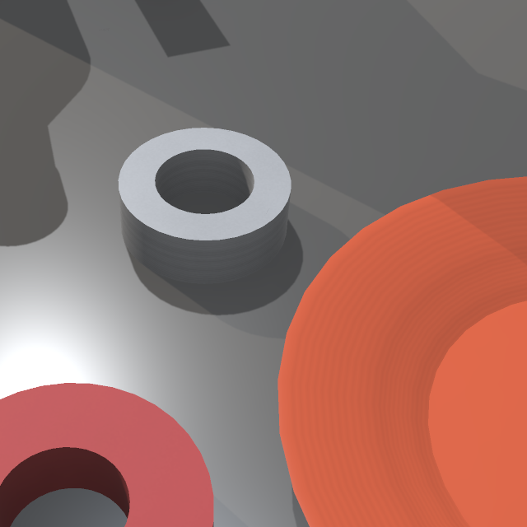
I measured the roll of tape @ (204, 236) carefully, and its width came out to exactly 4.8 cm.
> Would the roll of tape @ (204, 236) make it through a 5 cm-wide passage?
Yes.
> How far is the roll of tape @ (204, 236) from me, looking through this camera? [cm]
Around 25.7 cm.
